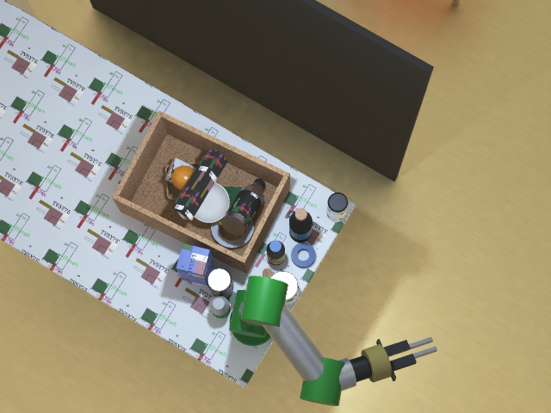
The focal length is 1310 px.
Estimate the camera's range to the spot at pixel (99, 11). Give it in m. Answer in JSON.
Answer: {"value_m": 4.58}
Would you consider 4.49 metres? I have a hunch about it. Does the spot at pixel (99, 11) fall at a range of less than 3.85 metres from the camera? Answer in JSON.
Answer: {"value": false}
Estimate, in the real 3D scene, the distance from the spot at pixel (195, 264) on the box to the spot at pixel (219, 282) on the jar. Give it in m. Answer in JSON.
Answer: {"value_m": 0.1}
